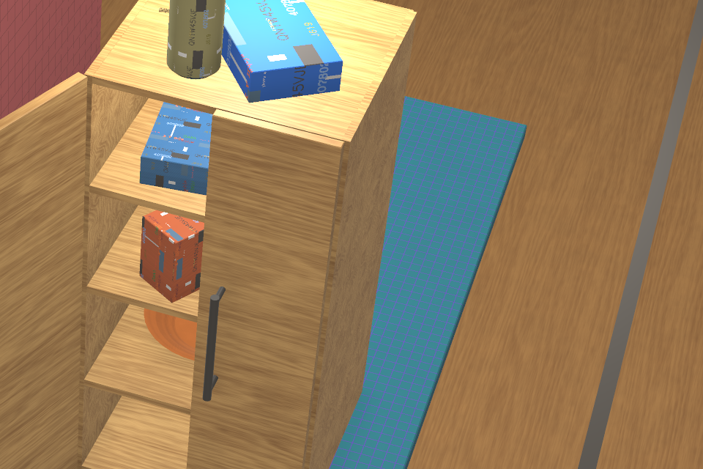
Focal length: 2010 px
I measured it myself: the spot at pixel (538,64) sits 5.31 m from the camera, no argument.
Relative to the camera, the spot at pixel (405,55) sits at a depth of 2.63 m.
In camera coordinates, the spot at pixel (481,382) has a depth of 4.31 m.
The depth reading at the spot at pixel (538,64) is 5.31 m.
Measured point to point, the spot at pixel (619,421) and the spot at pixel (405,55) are 1.82 m apart.
